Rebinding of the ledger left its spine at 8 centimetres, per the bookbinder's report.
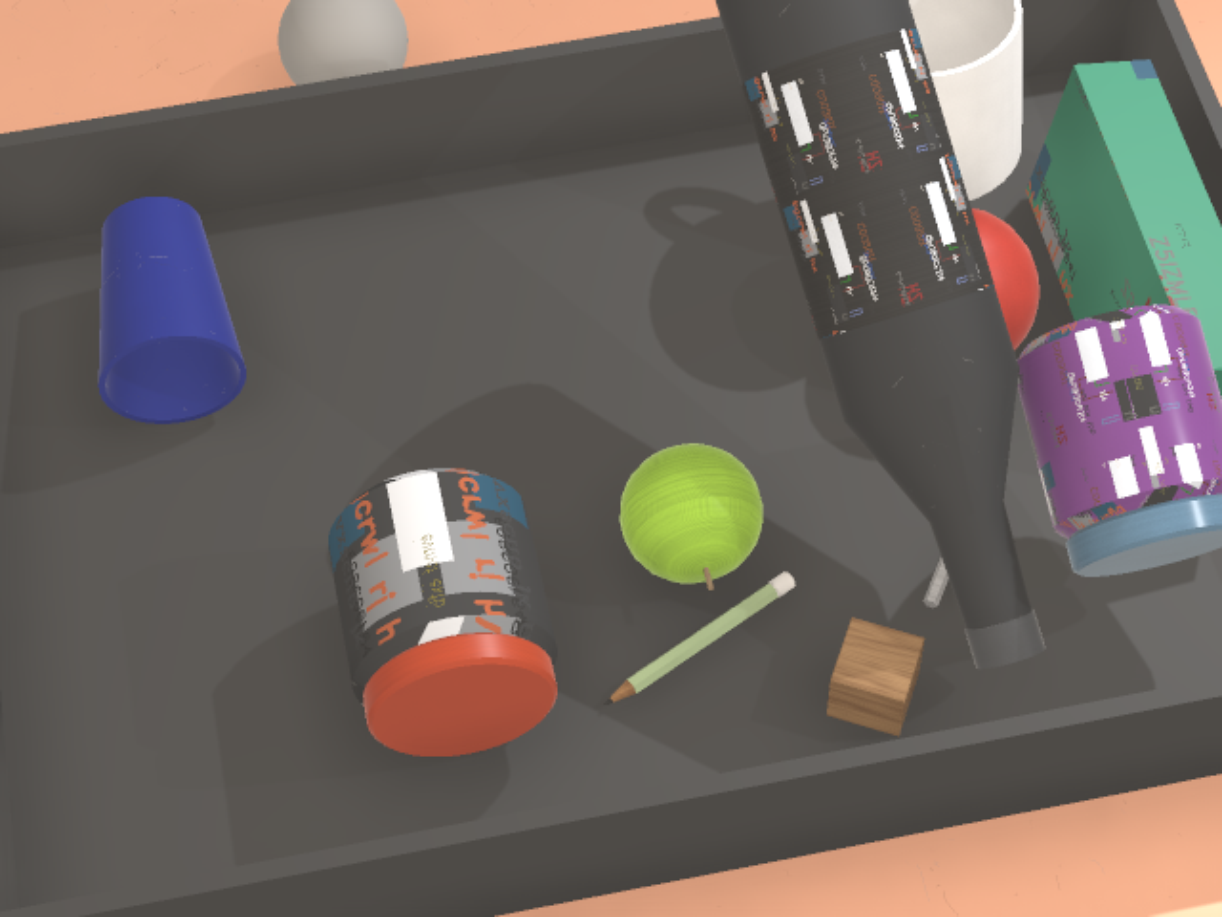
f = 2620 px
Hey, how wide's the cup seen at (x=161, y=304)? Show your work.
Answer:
Distance from the camera ~ 118.7 cm
Edges: (100, 310), (228, 310)
Size in the image = 228 - 100 = 128 px
True size = distance from the camera * size in the image / focal length = 118.7 * 128 / 2620 = 5.8 cm
